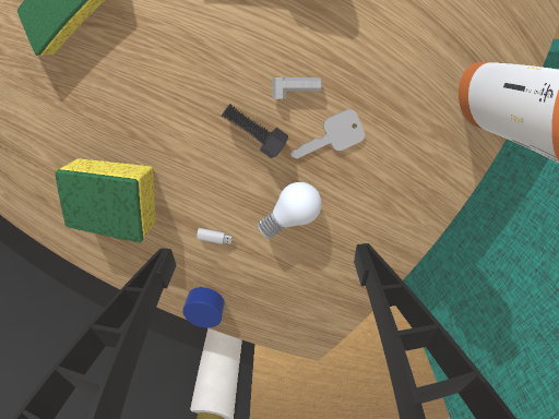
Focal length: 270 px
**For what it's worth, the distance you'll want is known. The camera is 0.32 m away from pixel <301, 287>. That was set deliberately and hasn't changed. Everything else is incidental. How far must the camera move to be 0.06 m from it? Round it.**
0.26 m

